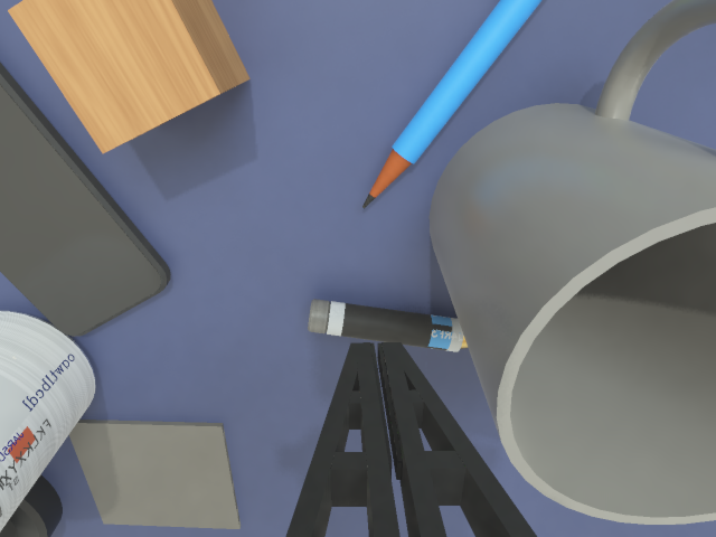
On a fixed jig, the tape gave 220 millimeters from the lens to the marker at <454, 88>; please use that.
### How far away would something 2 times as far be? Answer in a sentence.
That would be 440 millimeters.

